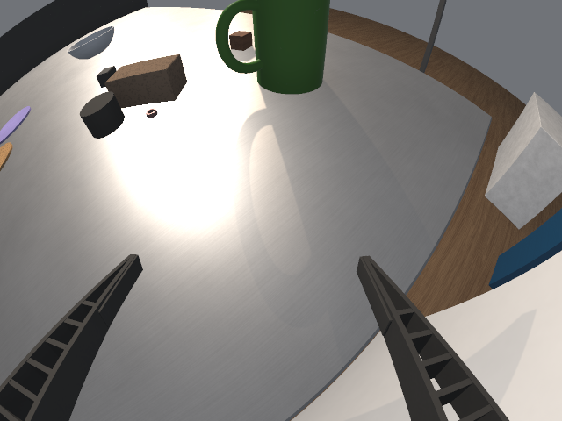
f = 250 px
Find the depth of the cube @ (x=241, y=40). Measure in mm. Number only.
257
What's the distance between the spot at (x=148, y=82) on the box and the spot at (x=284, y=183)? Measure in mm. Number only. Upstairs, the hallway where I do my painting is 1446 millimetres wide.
165
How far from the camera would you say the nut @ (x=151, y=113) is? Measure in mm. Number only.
190
